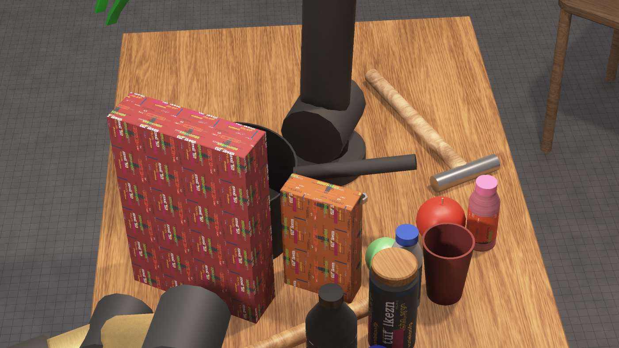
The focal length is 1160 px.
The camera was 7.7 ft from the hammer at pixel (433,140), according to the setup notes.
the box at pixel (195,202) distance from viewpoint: 6.2 ft
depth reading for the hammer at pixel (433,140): 7.7 ft
